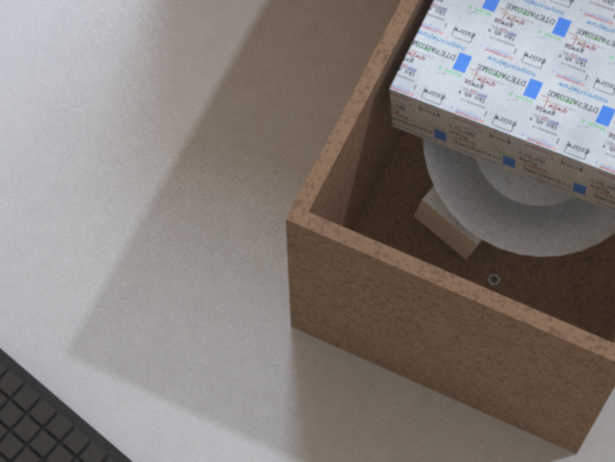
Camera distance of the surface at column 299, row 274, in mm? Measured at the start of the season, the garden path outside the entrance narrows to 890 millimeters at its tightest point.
1176 millimeters

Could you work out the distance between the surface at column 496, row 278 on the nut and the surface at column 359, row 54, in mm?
252 millimeters

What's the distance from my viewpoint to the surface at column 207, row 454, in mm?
1248 millimeters

